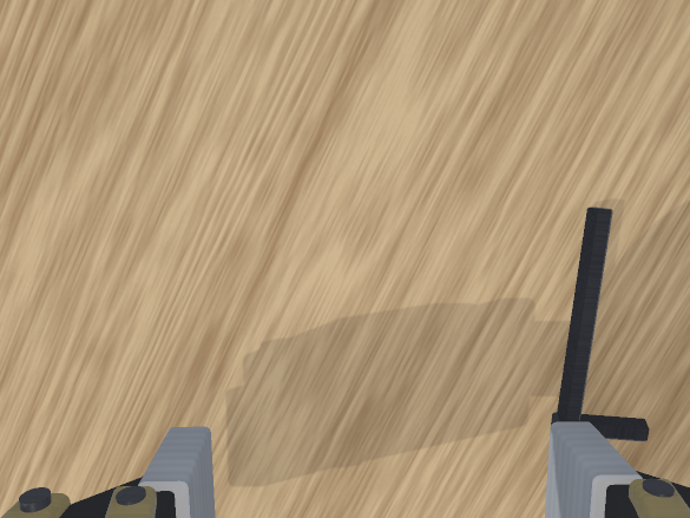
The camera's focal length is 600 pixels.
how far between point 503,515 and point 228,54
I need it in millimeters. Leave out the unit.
116

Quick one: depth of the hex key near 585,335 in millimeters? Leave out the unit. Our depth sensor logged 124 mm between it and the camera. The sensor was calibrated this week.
124

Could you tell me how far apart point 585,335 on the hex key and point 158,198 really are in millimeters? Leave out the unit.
92

